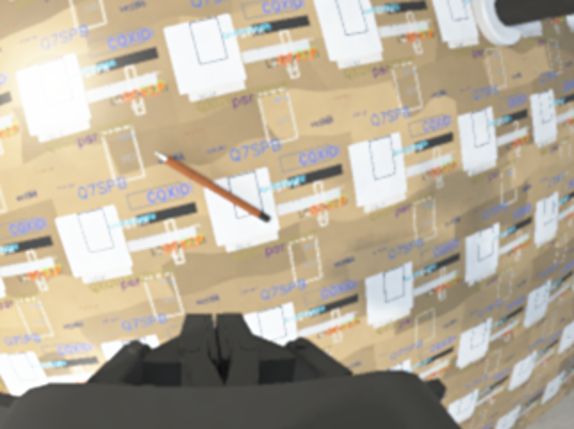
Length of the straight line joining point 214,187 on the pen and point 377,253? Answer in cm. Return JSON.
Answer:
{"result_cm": 21.1}
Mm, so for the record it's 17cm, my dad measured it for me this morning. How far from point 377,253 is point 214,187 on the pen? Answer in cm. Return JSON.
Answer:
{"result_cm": 17}
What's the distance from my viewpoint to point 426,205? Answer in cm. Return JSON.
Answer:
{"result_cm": 36.4}
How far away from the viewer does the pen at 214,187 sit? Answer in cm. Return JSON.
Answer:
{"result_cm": 29.4}
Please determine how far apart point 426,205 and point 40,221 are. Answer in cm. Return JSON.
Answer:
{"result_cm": 35.8}
